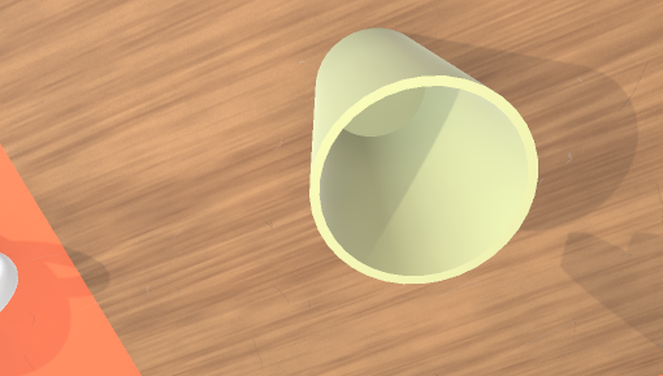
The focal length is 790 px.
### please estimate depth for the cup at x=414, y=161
12.3 inches

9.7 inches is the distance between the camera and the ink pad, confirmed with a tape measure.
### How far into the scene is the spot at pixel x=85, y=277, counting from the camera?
14 inches

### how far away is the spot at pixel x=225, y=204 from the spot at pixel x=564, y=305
6.7 inches

